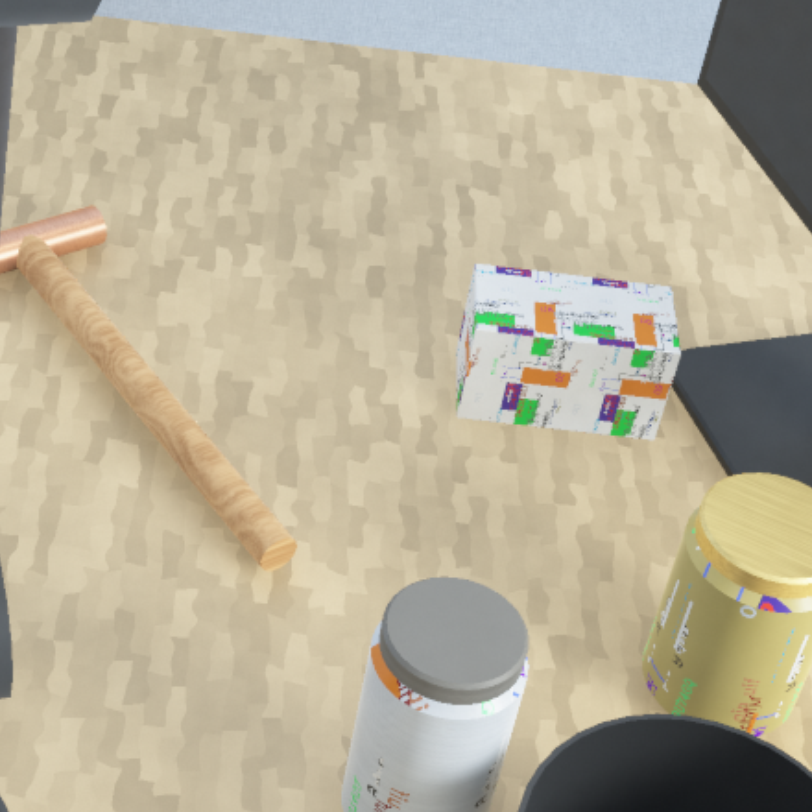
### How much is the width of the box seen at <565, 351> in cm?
13.5 centimeters

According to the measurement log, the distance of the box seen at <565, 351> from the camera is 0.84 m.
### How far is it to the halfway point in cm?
42 centimeters

